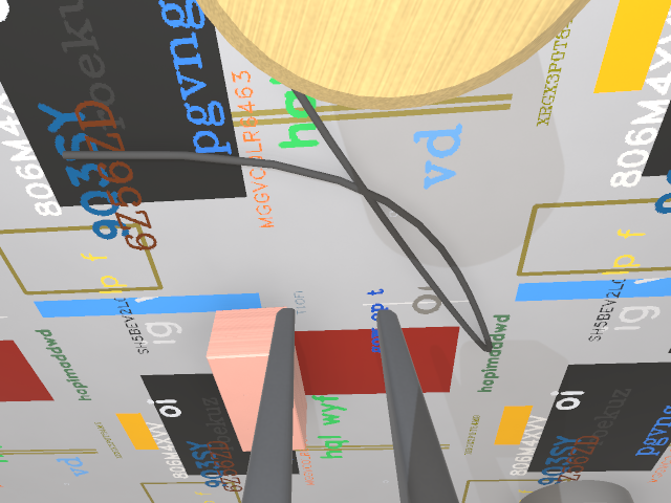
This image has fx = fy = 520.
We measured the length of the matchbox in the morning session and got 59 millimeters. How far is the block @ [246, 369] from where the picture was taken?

272 millimeters.

